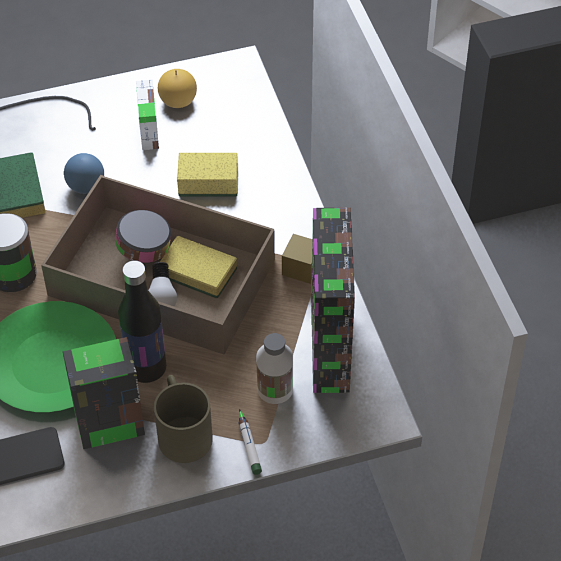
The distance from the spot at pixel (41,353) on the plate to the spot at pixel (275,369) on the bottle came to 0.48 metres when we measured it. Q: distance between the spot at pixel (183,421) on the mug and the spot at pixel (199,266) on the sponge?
0.35 metres

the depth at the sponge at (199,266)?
It's 2.98 metres away.

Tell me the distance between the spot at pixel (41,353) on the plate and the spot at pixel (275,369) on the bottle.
0.48 metres

